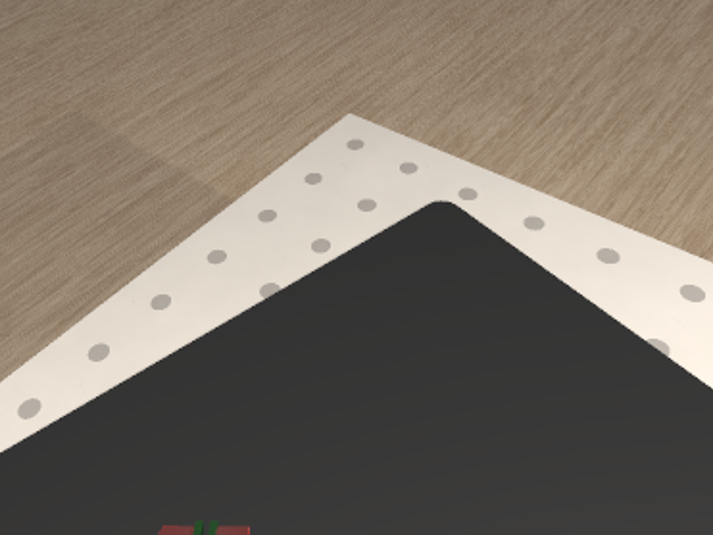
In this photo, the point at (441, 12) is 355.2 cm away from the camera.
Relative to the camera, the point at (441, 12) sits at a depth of 355.2 cm.
